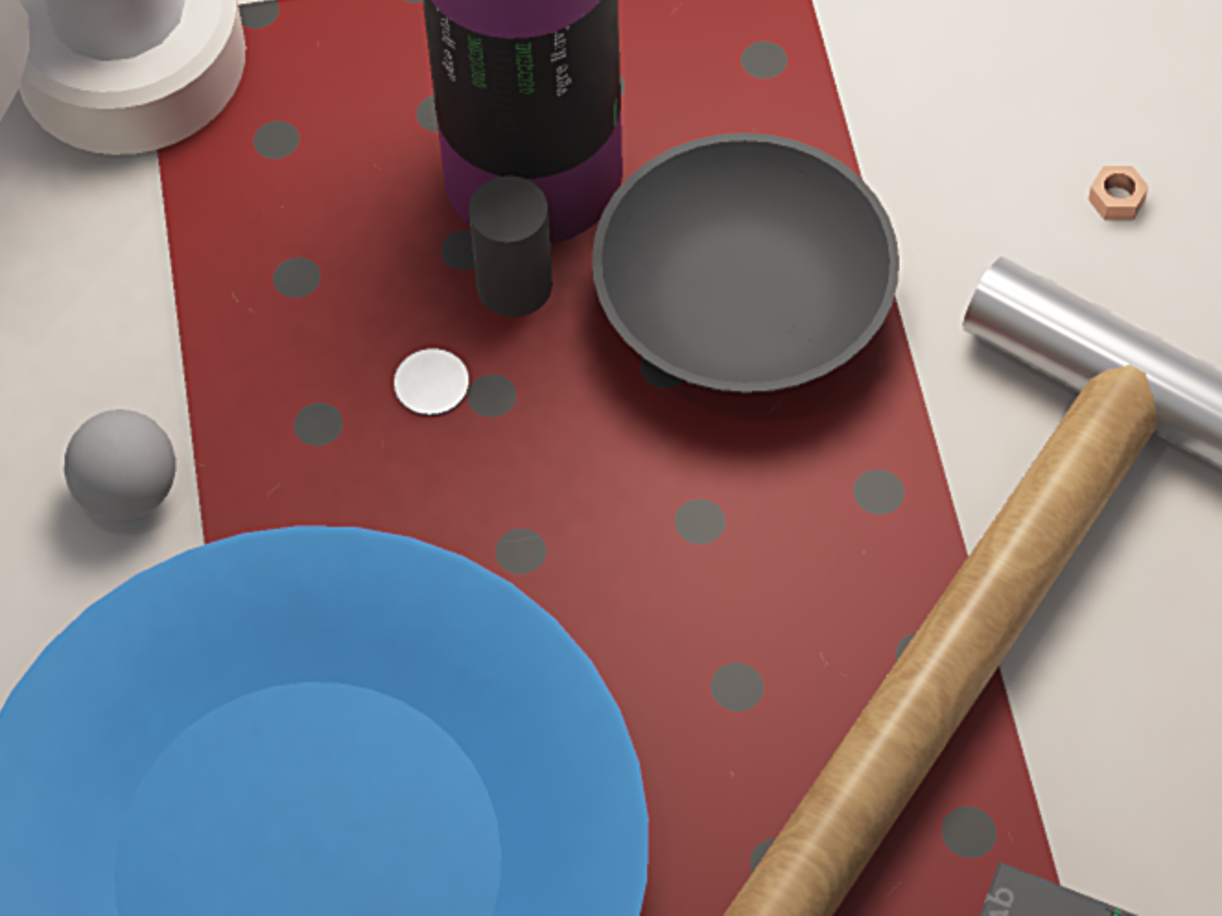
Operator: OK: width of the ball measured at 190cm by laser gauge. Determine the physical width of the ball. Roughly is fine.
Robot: 190cm can't be right. It looks like about 3cm.
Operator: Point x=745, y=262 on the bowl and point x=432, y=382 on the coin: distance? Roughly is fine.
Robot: 11cm
